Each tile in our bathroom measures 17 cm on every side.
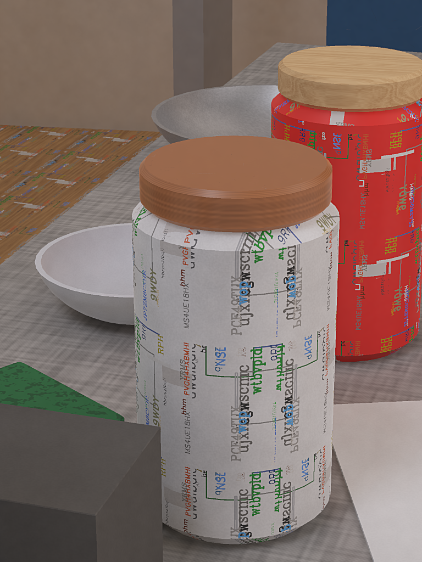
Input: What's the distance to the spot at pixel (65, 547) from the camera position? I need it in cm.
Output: 46.2 centimeters.
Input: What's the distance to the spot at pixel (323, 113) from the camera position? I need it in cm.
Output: 65.3 centimeters.
